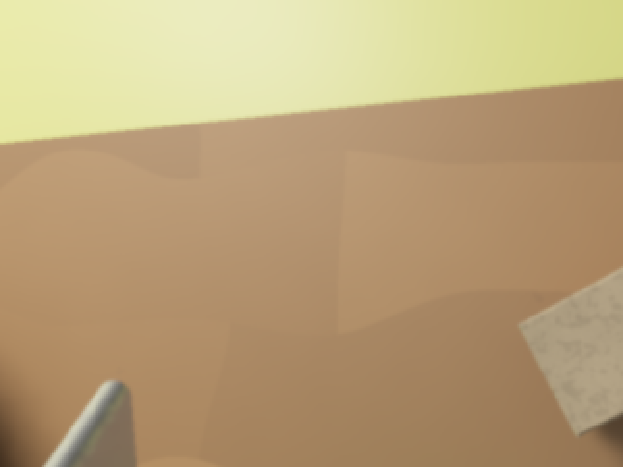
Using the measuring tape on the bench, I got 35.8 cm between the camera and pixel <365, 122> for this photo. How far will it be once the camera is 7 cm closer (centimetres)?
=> 28.8
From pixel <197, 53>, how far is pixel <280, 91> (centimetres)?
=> 4.8
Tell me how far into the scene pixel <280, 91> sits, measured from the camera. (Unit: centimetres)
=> 38
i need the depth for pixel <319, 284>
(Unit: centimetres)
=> 36.1
